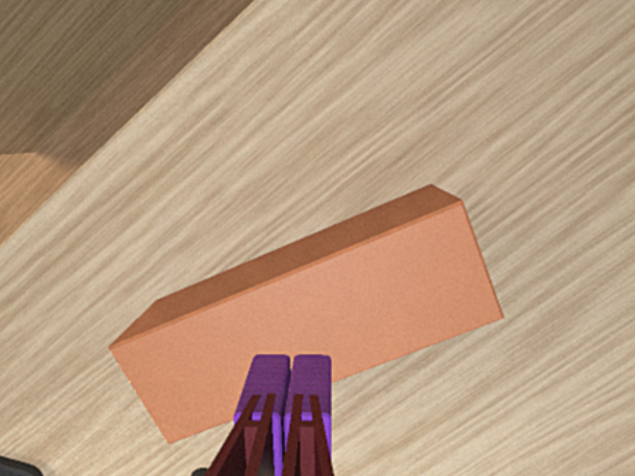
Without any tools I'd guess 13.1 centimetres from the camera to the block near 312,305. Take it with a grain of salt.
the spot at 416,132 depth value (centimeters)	19.6
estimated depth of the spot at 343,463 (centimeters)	24
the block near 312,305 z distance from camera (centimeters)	16.2
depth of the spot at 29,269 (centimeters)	21.7
